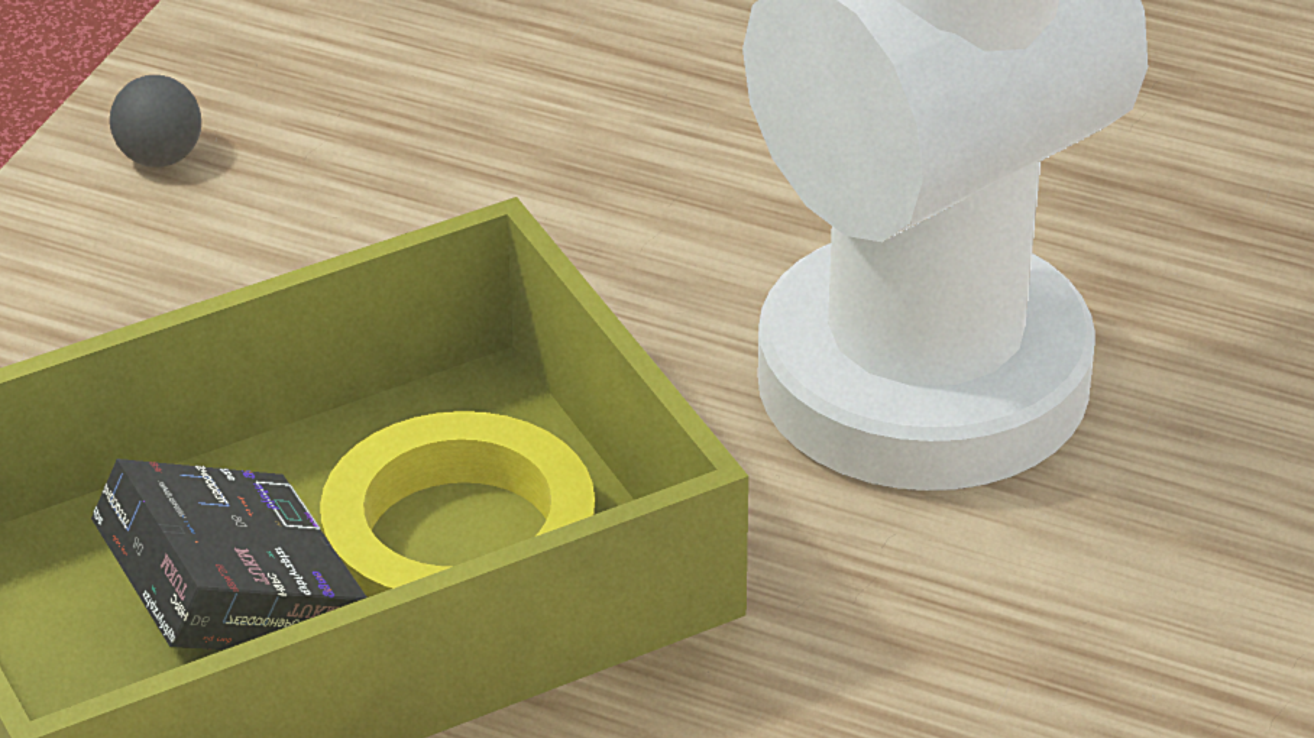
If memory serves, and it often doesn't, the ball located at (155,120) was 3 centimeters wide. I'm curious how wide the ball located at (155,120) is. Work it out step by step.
Distance ≈ 156.2 cm
Edge pixels: (123, 88), (187, 152)
Size in pixels = √((187 - 123)² + (152 - 88)²) = 91 px
Focal length ≈ 3420 px
Real size = distance · size in pixels / focal length = 156.2 · 91 / 3420 = 4.2 cm
